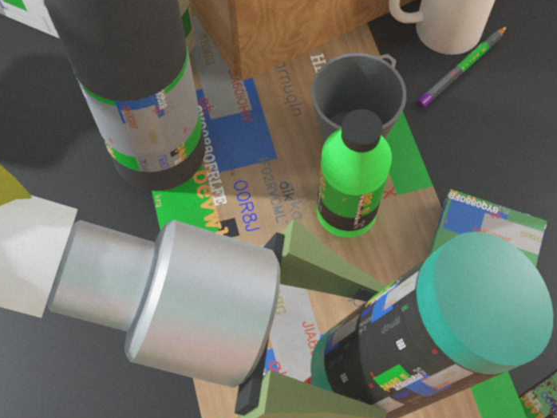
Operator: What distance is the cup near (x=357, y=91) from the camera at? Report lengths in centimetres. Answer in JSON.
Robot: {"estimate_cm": 70}
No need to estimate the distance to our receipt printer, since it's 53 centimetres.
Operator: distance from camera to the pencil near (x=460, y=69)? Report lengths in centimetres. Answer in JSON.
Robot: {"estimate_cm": 73.8}
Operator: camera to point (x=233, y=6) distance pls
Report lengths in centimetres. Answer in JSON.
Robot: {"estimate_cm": 64.6}
